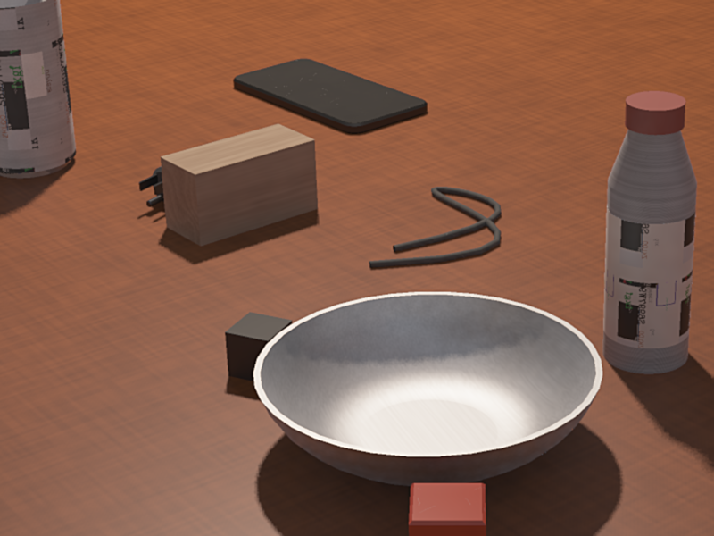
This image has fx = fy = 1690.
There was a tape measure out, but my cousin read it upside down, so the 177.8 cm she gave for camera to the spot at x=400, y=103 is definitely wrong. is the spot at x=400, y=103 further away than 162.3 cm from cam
no
